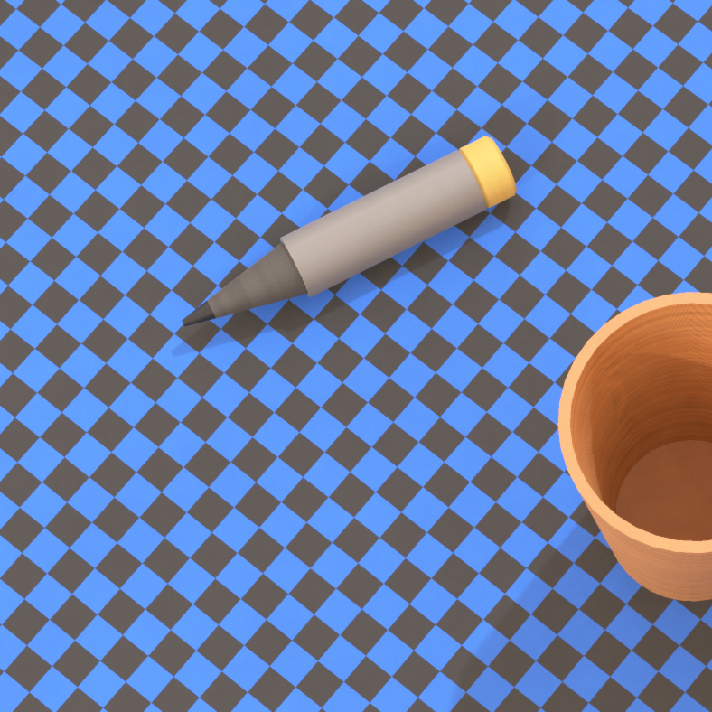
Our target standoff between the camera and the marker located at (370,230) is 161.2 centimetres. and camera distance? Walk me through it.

True size ≈ 1.8 cm
Edges: (330, 213), (359, 272)
Size in pixels = √((359 - 330)² + (272 - 213)²) = 66 px
Focal length ≈ 3300 px
Distance from the camera = focal length × true size / size in pixels = 3300 × 1.8 / 66 = 90.0 cm
